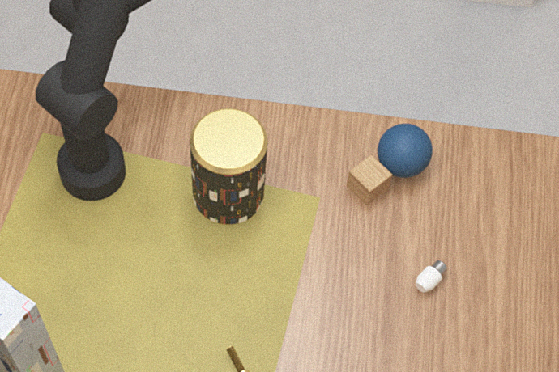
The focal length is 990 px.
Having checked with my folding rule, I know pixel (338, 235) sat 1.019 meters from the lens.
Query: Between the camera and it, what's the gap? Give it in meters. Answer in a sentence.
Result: The depth is 1.019 meters.
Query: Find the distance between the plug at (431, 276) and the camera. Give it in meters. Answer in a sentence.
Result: It's 0.98 meters away.
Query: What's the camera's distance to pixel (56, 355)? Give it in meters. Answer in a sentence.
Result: That's 0.885 meters.
